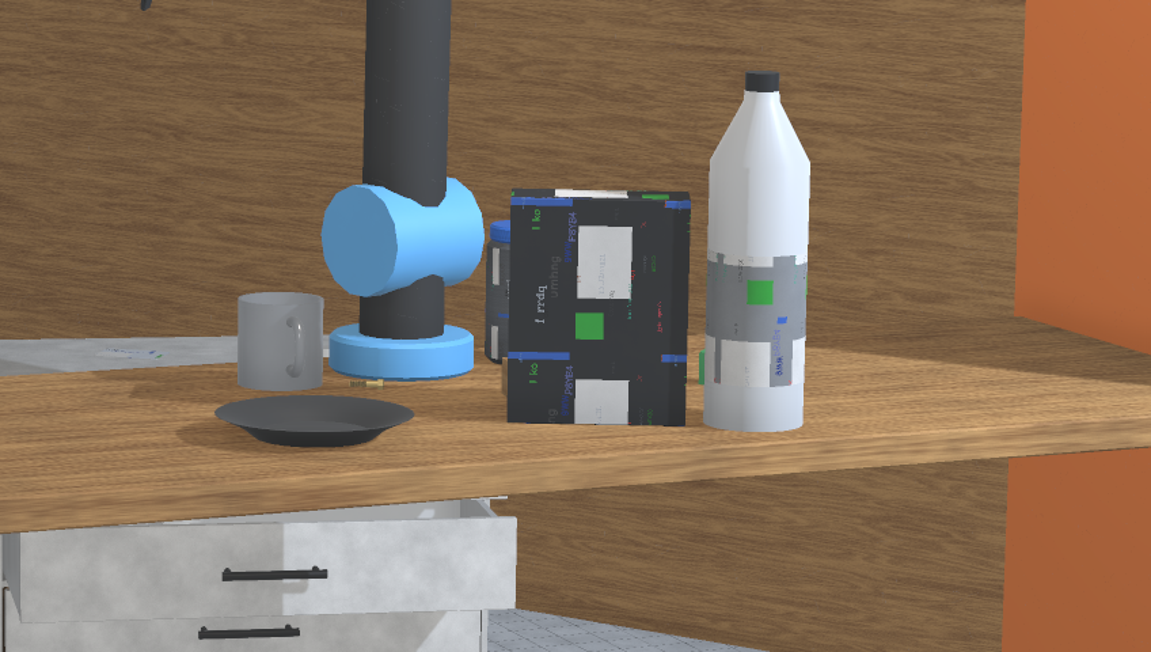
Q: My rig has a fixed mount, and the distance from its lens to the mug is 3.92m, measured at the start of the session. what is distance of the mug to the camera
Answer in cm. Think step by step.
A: Distance ≈ 392.0 cm (from the question)
No estimate is needed, so the answer is 392.0 cm.
